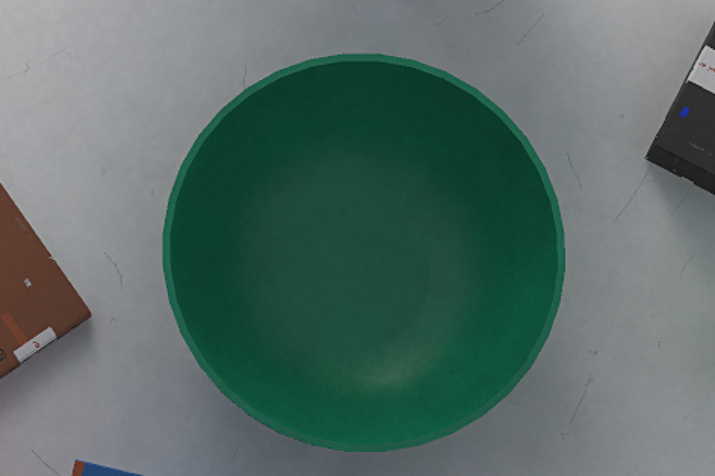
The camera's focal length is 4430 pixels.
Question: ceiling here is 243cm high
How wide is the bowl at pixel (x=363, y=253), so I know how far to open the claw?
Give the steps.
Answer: Depth ≈ 174.6 cm
Opposite edges: (164, 252), (564, 252)
Size in pixels = 564 - 164 = 400 px
Physical size = depth · size in pixels / focal length = 174.6 · 400 / 4430 = 15.8 cm
